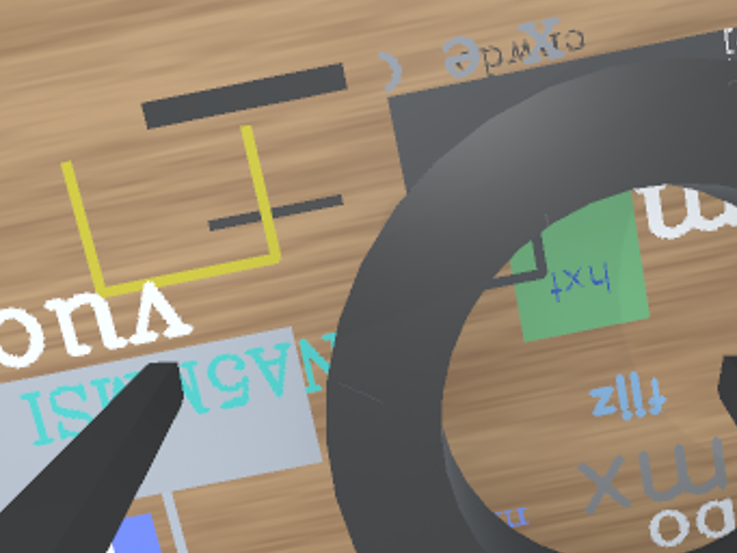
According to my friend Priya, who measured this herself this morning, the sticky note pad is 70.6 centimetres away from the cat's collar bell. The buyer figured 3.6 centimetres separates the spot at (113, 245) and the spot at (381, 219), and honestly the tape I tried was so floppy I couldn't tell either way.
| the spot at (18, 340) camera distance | 14.6 centimetres |
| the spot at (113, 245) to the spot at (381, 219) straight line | 5 centimetres |
